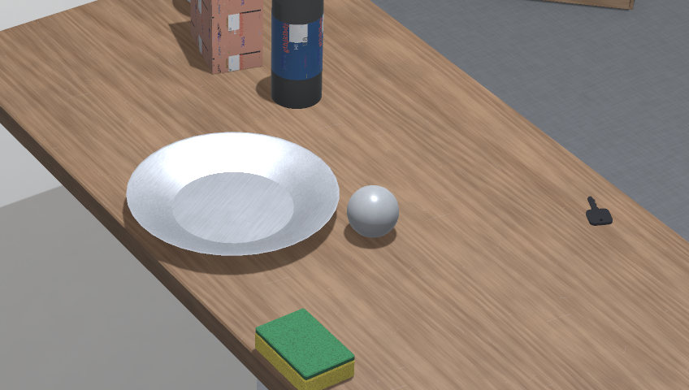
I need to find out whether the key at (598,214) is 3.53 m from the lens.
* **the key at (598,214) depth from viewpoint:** 2.65 m.
